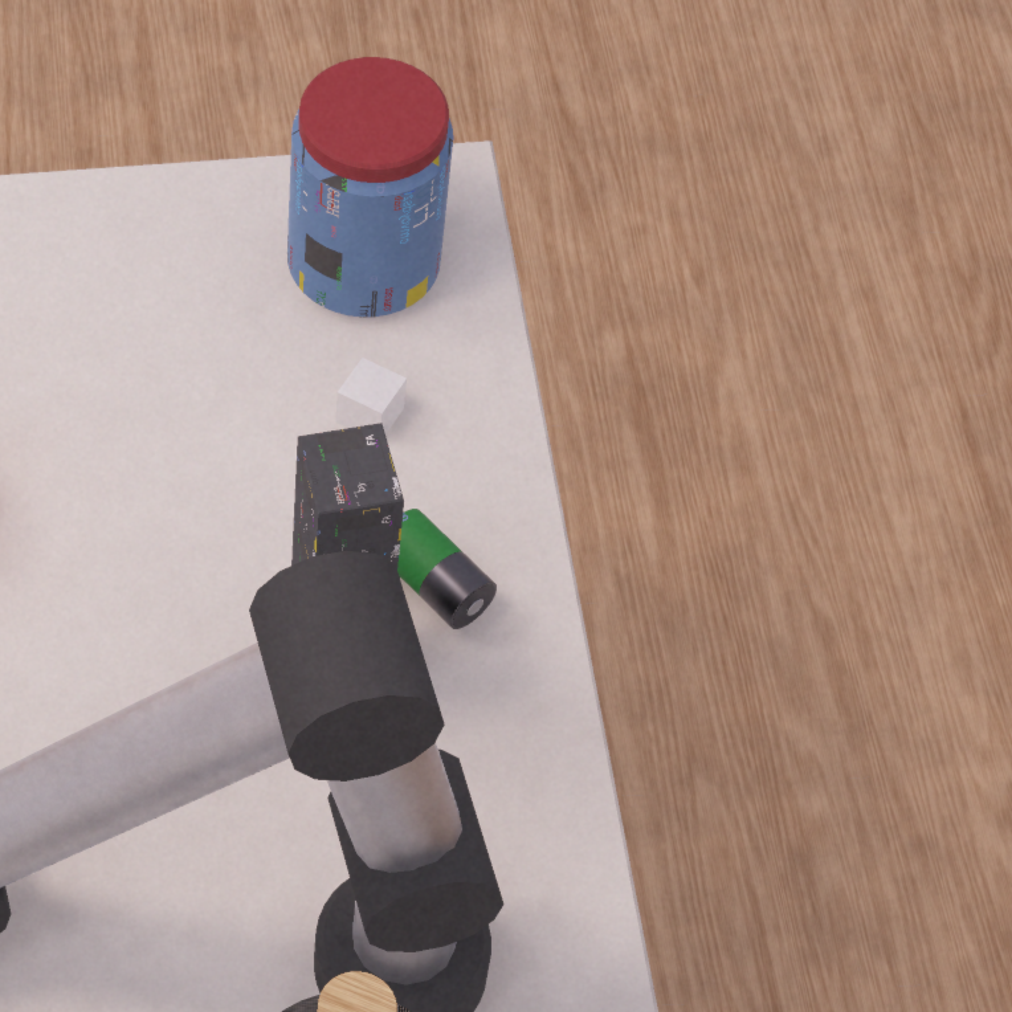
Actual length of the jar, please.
0.15 m.

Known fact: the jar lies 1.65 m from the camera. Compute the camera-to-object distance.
1.65 m.

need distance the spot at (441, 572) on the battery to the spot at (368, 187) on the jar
0.21 m.

